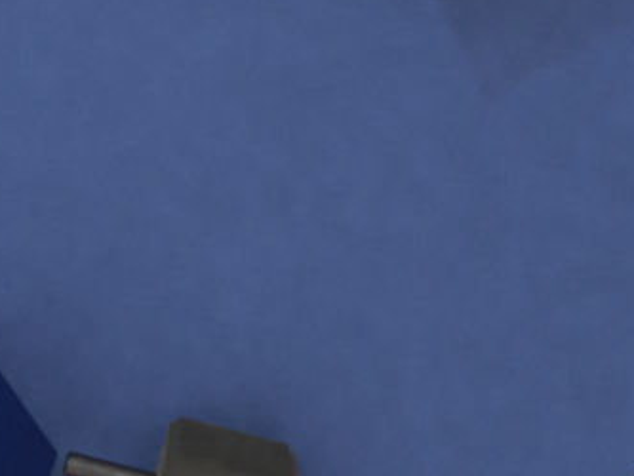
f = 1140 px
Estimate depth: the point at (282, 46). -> Approximately 19.3 cm
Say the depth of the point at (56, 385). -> Approximately 20.5 cm
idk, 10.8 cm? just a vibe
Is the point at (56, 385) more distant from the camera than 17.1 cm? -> Yep
